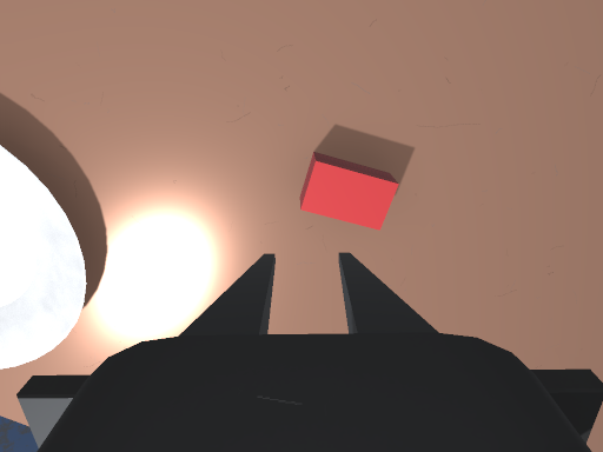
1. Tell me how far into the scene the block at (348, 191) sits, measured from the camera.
26.5cm.
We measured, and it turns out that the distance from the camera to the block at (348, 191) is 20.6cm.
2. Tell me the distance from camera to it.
20.6cm.
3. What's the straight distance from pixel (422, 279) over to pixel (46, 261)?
23.6cm.
